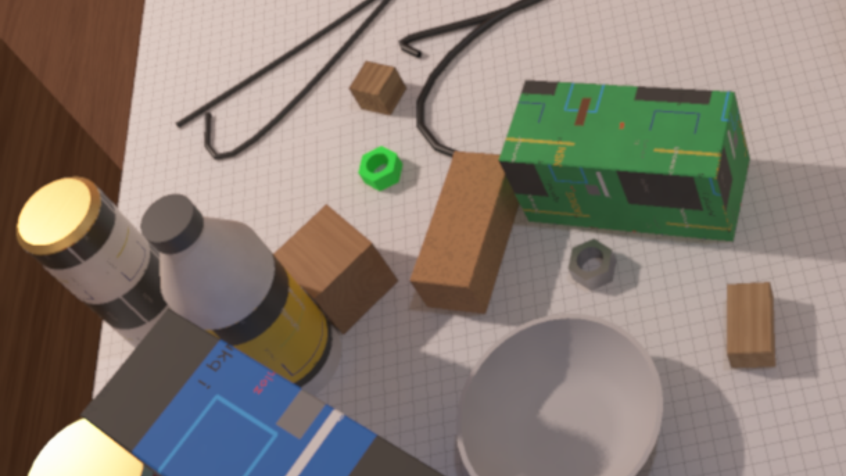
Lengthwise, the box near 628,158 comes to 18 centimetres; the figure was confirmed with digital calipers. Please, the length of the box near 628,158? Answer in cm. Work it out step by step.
Real size = 18.0 cm (given)
So the length is 18.0 cm.
